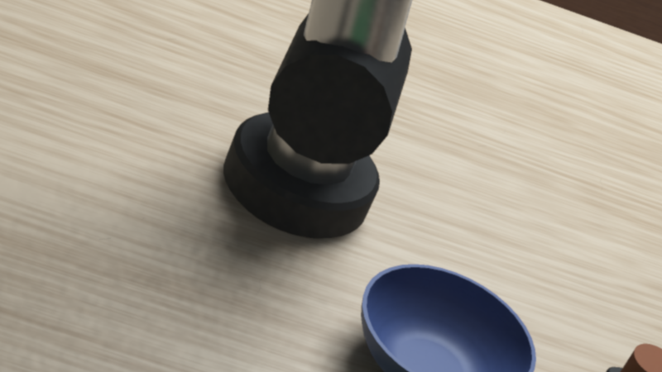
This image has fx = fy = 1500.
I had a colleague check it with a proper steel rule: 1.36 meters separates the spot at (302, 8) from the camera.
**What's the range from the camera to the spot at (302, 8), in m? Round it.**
1.36 meters.

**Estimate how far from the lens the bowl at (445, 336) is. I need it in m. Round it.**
Around 1.05 meters.

